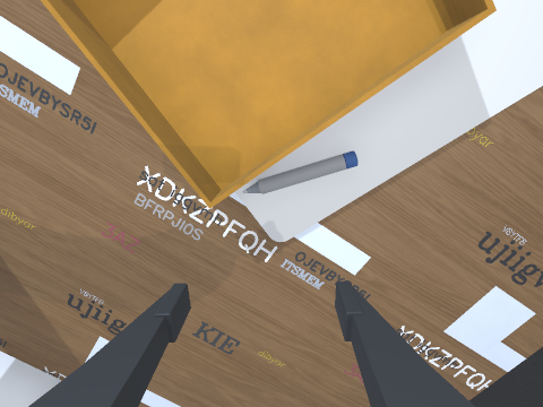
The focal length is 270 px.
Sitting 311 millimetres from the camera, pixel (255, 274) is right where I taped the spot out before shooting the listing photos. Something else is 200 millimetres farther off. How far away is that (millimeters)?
511 millimetres

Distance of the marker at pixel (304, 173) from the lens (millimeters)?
254 millimetres

